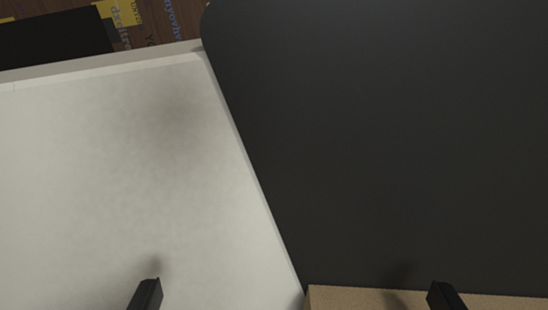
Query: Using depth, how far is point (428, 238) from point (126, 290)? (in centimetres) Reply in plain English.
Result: It's about 13.6 cm.
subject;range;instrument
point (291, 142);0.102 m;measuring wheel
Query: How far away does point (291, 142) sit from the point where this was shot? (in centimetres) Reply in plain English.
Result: 10.2 cm.
